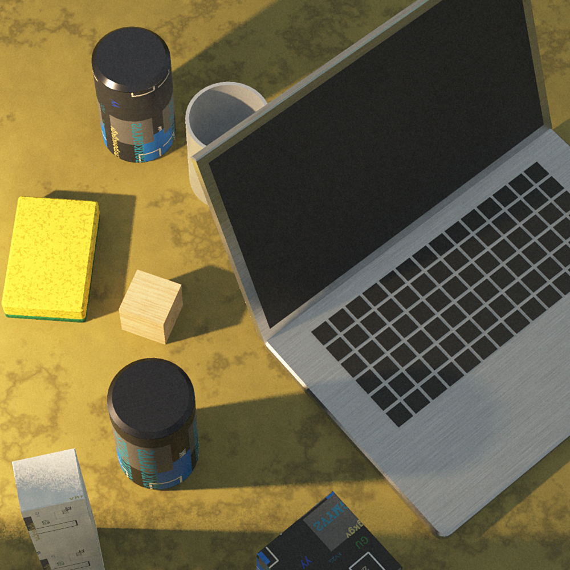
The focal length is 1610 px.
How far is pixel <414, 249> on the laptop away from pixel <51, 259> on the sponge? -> 12.2 inches.
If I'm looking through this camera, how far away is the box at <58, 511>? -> 44.1 inches.
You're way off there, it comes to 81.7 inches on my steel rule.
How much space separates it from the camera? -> 81.7 inches.
